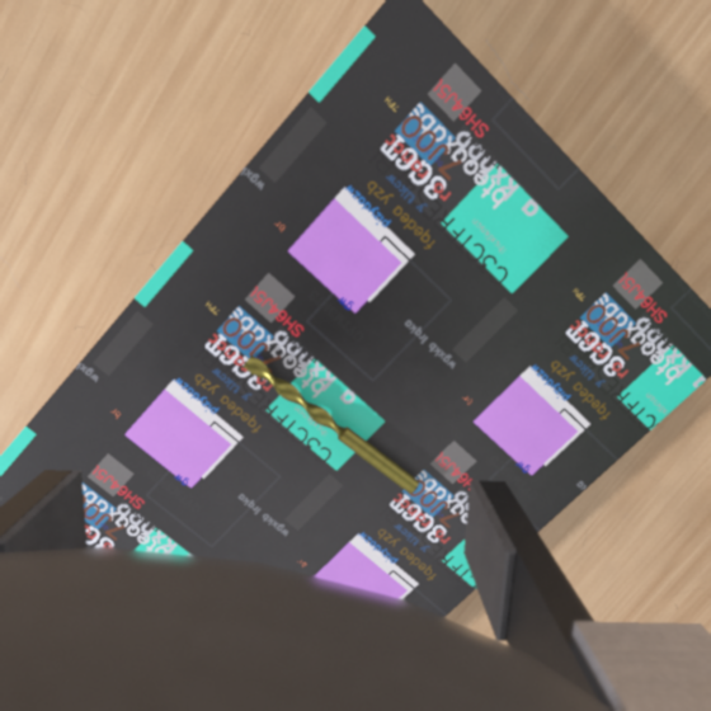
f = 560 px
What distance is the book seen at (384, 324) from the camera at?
approx. 145 mm
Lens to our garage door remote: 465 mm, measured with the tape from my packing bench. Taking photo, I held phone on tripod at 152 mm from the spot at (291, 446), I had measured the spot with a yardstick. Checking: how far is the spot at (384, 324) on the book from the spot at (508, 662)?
approx. 121 mm
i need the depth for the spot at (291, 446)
152 mm
